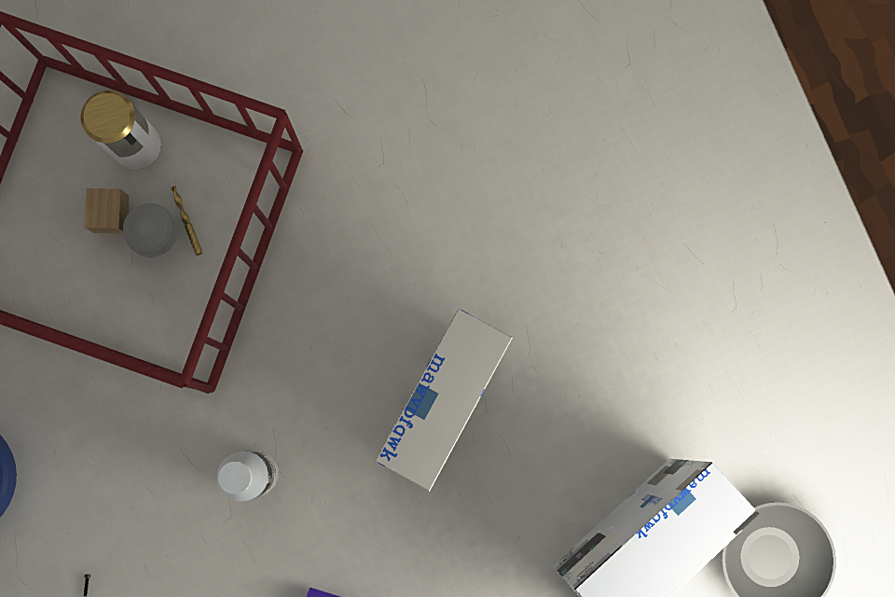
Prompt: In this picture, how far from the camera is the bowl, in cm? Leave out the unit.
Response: 135.8

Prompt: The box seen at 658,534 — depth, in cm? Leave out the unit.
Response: 115.5

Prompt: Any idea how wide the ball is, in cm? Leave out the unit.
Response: 5.5

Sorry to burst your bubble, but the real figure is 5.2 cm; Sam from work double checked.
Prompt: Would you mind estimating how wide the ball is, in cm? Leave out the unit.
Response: 5.2

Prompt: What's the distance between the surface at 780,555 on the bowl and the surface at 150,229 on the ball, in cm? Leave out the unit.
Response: 70.1

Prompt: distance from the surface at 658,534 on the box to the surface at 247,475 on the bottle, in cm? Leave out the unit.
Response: 36.4

